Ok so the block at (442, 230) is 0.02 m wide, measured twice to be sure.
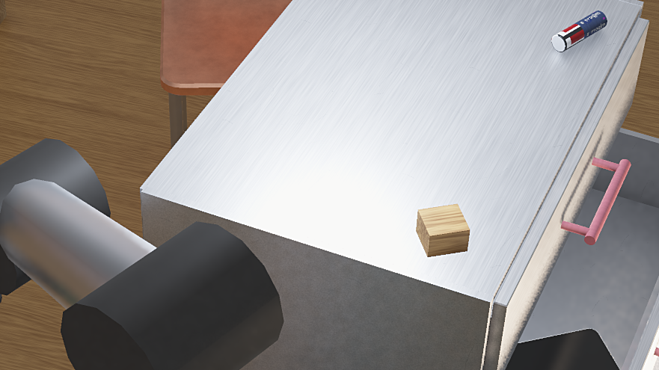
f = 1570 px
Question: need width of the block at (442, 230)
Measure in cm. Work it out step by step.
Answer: Actual span ≈ 2.0 cm, as given
There's nothing to calculate: the width is 2.0 cm.
